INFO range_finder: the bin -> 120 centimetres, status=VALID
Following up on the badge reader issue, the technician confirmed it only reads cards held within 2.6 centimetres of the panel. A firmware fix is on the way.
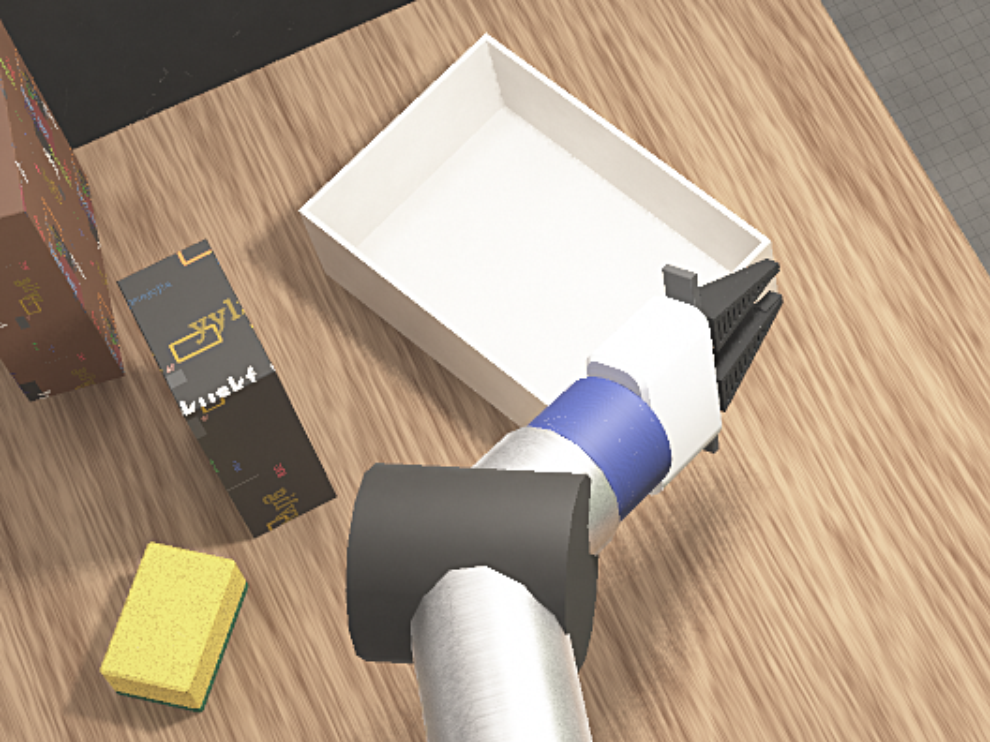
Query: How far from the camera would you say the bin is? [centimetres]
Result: 120 centimetres.
